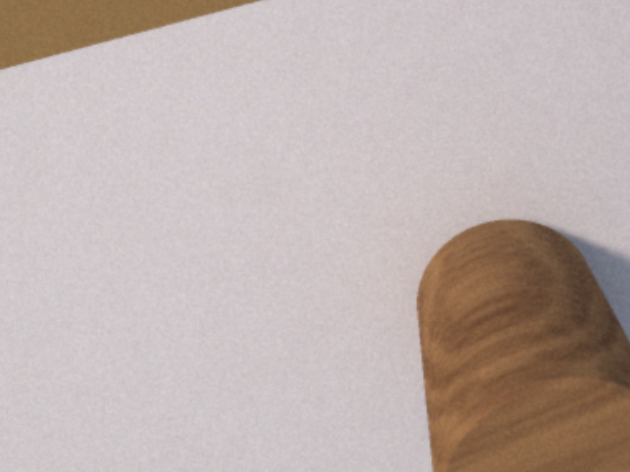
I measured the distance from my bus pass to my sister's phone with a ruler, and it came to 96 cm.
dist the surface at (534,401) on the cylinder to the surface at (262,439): 10.1 cm
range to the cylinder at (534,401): 13.1 cm
